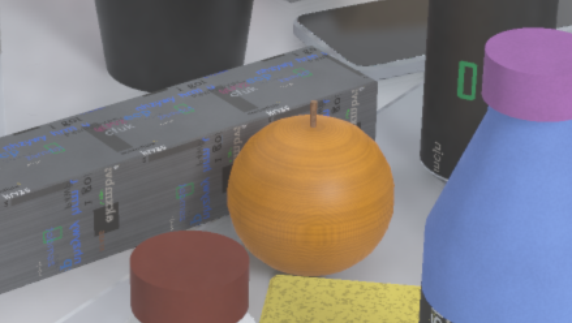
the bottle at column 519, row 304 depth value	19.5in
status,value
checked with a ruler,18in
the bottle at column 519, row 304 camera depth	18in
